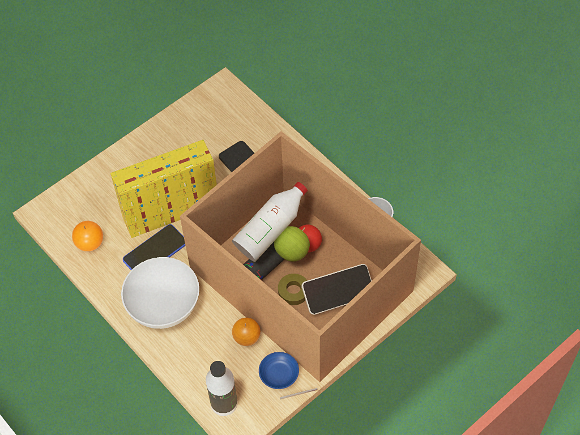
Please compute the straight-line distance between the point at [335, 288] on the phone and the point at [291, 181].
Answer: ~28 centimeters
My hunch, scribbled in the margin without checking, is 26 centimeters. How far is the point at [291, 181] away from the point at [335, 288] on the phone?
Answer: ~28 centimeters
